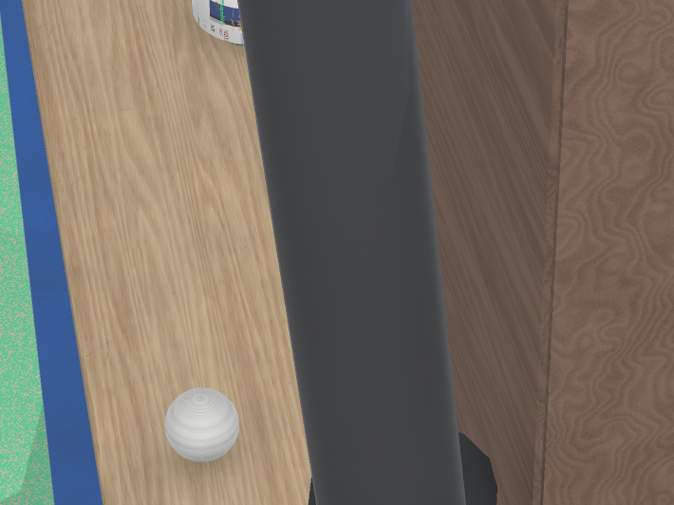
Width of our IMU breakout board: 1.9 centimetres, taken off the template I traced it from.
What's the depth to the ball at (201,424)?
Roughly 154.2 centimetres from the viewpoint.
